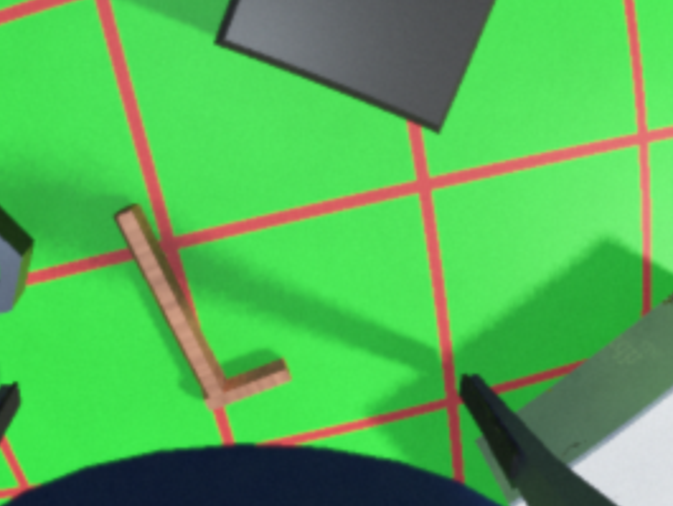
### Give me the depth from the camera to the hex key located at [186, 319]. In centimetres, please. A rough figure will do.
13

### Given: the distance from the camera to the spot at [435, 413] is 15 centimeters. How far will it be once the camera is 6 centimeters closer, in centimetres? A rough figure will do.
9

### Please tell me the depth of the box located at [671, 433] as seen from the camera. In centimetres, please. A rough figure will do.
13

